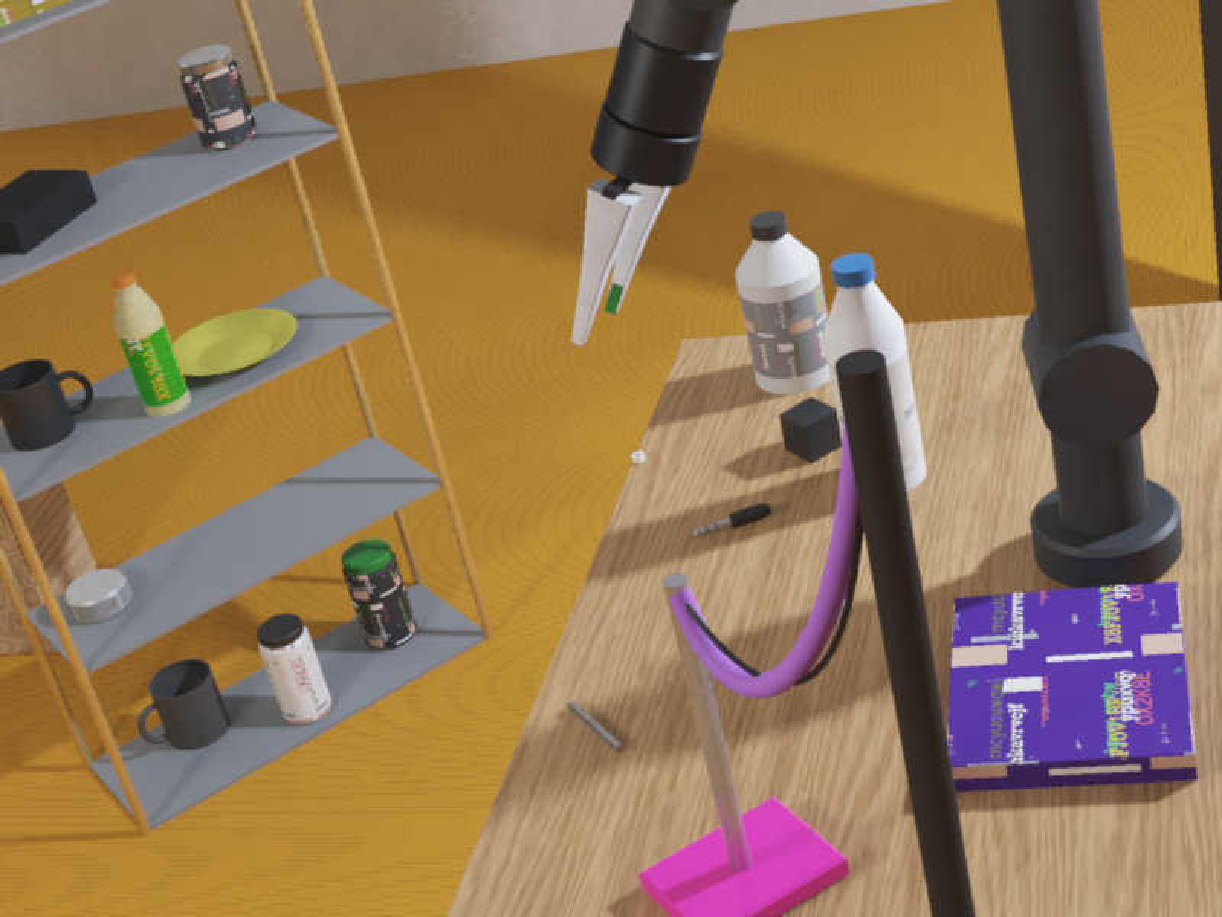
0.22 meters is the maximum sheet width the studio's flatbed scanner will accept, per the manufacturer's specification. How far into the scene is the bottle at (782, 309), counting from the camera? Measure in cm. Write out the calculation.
Physical size ≈ 6.6 cm
Opposite edges: (743, 309), (822, 295)
Apparent size = √((822 − 743)² + (309 − 295)²) = 80 px
Focal length ≈ 2120 px
Distance = focal length × physical size ÷ apparent size = 2120 × 6.6 ÷ 80 = 174.9 cm
